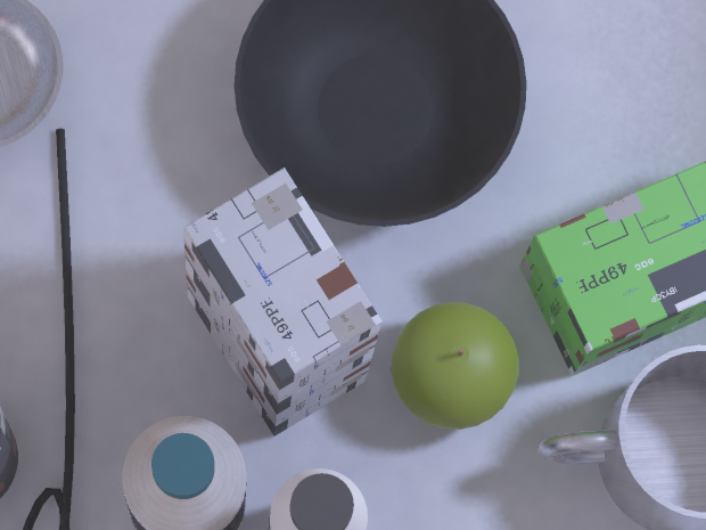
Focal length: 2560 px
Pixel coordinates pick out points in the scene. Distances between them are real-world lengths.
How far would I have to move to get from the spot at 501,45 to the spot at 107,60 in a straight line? 0.22 m
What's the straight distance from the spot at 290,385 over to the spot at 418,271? 0.17 m
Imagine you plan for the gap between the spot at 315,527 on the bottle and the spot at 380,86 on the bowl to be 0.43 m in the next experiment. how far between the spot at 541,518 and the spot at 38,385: 0.27 m
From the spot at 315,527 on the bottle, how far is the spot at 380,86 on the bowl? 0.29 m
